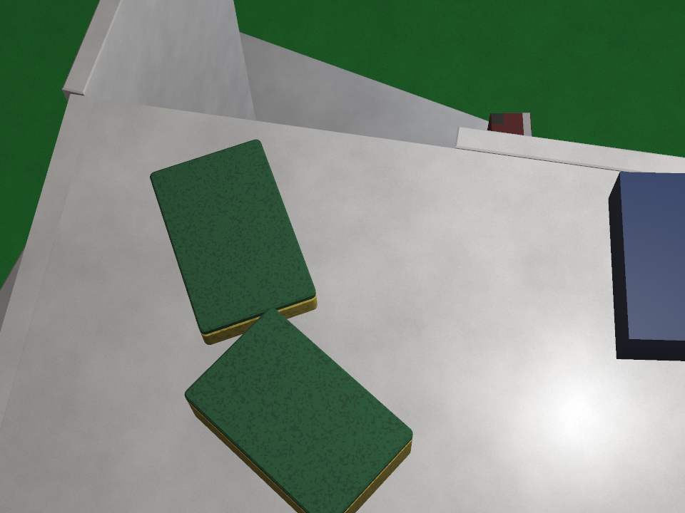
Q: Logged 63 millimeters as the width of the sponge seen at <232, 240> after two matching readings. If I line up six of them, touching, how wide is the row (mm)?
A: 378
